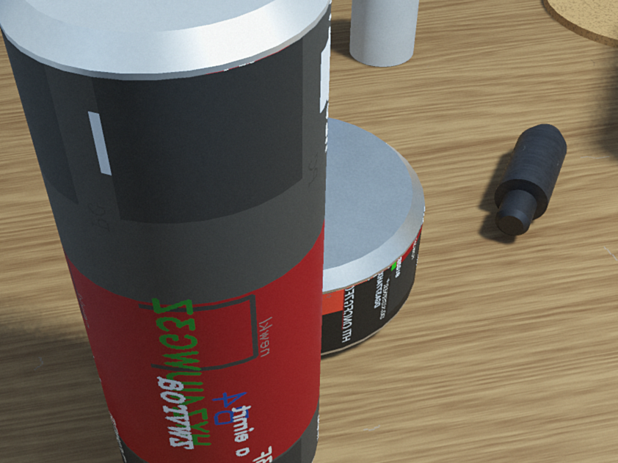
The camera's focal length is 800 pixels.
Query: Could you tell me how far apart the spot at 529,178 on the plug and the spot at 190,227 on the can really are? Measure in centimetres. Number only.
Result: 17.3
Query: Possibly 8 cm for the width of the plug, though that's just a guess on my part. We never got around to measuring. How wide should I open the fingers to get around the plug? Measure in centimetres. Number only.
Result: 1.7
